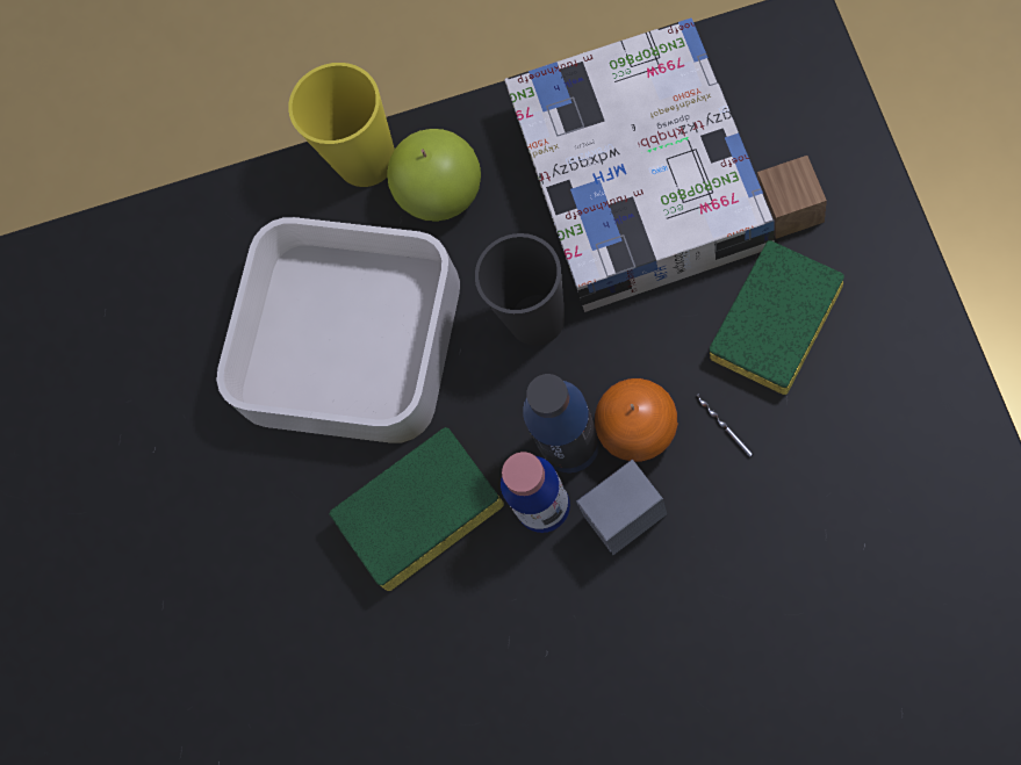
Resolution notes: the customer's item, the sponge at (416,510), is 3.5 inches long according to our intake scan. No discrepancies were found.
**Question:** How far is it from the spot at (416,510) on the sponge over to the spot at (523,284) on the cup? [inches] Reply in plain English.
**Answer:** It comes to 6.3 inches.

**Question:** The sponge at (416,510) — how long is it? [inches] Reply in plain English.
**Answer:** According to the information above, 3.5 inches.

